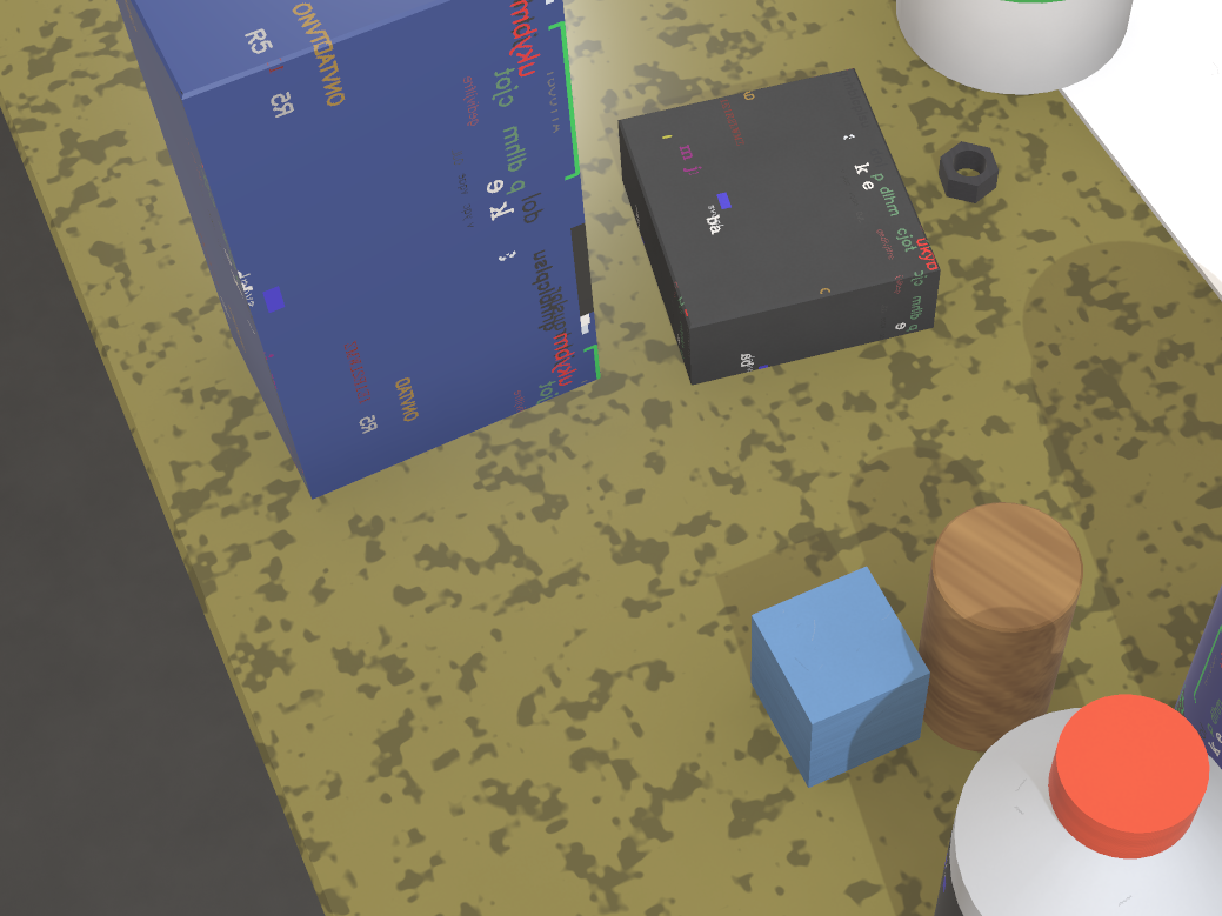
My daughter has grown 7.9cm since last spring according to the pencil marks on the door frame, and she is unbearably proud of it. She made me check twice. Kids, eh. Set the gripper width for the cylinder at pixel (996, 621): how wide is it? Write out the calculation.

Distance ≈ 52.3 cm
Edge pixels: (924, 609), (1065, 644)
Span in pixels = √((1065 − 924)² + (644 − 609)²) = 145 px
Focal length ≈ 2140 px
Real span = distance × span in pixels ÷ focal length = 52.3 × 145 ÷ 2140 = 3.5 cm
